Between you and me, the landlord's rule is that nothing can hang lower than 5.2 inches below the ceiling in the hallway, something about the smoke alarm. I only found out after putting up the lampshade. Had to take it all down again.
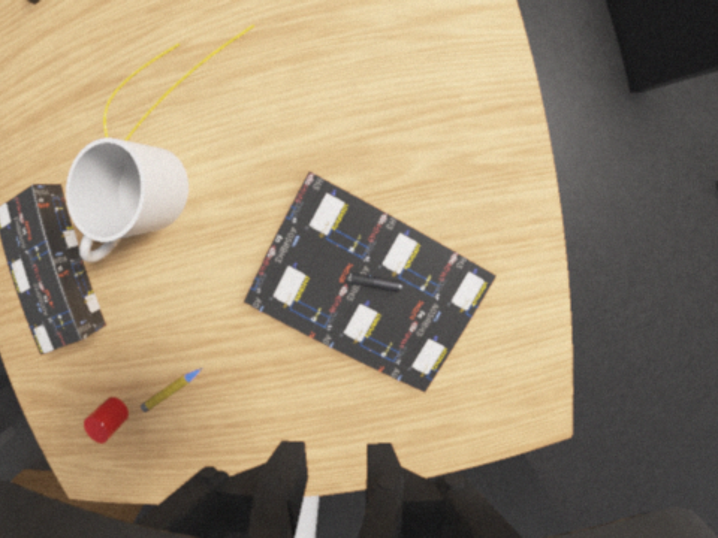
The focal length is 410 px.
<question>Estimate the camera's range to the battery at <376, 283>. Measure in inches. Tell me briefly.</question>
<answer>Close to 14.1 inches.</answer>
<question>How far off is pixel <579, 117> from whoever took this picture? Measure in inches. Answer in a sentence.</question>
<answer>It's about 48 inches away.</answer>
